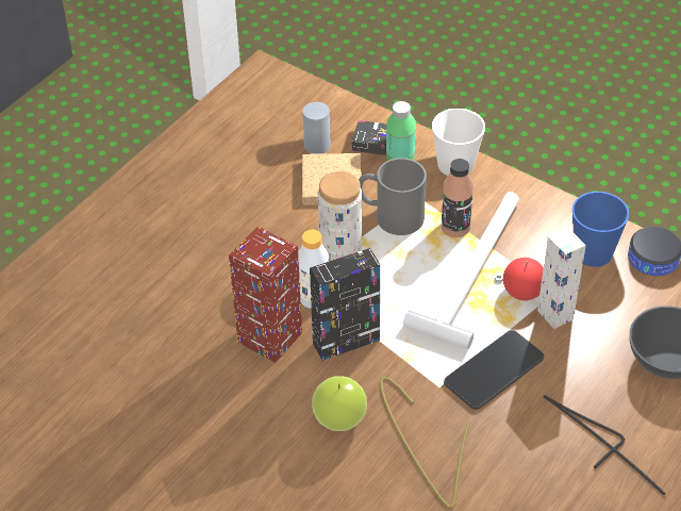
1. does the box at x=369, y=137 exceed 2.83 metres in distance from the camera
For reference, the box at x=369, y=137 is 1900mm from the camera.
no
